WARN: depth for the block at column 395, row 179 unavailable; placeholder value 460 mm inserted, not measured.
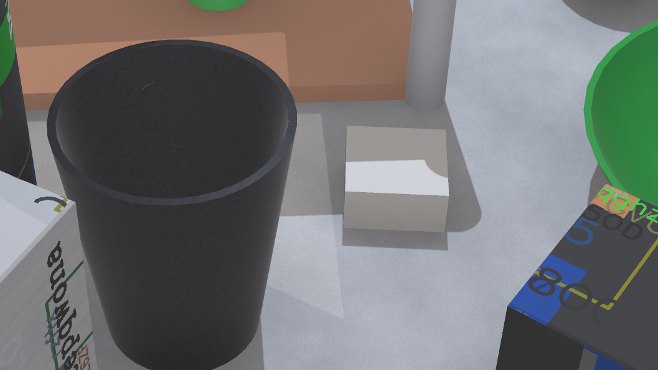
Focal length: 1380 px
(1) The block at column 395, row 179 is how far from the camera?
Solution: Somewhere near 550 mm.
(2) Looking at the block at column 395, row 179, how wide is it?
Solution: It's about 41 mm across.
